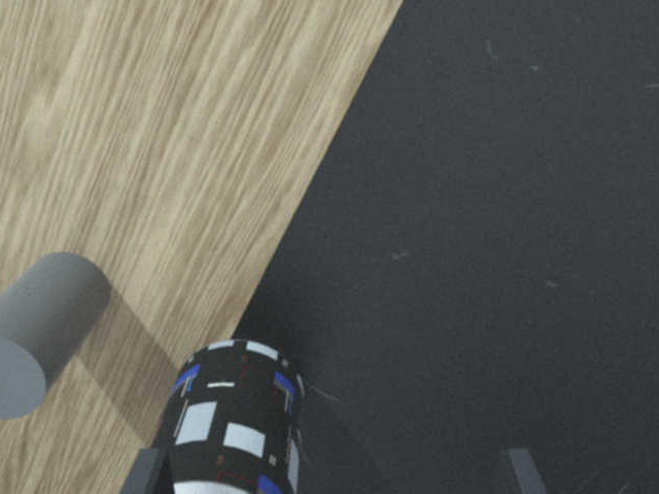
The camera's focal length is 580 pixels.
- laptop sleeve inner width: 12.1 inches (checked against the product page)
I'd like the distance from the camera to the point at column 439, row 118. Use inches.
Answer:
10.9 inches
